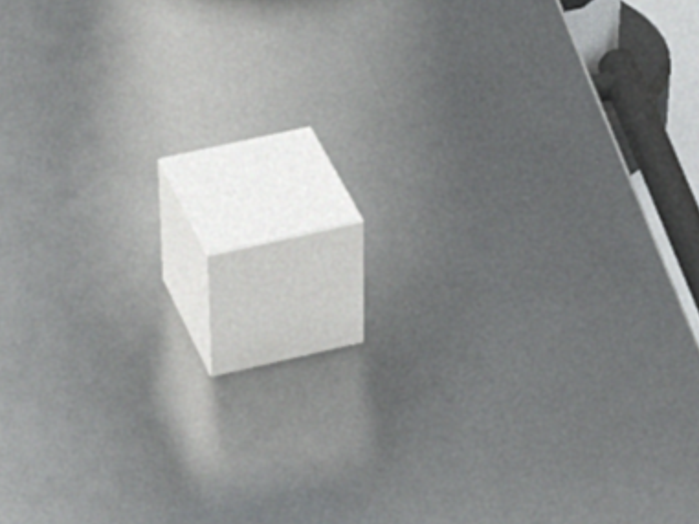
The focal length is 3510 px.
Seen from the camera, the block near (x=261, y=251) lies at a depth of 29.3 inches.
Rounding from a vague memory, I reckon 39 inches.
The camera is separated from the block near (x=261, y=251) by 29.3 inches.
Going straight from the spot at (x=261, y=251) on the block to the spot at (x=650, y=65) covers 21.3 inches.
